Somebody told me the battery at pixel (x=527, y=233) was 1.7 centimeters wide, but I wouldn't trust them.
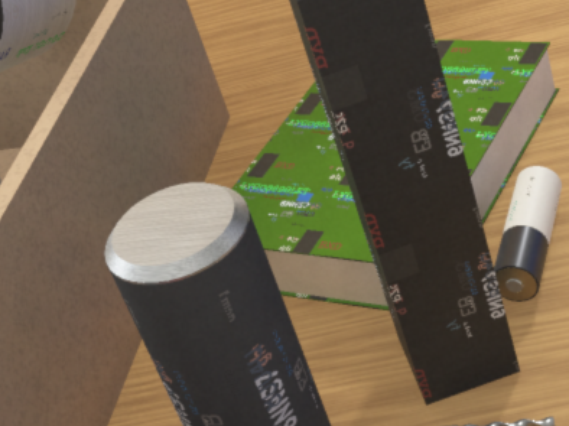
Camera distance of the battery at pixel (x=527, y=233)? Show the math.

True size: about 2.0 cm
Opposite edges: (504, 228), (549, 238)
Size in the image = sqrt((549 - 504)^2 + (238 - 228)^2) = 46 px
Focal length: about 1340 px
Distance from the camera = focal length * true size / size in the image = 1340 * 2.0 / 46 = 58.3 cm
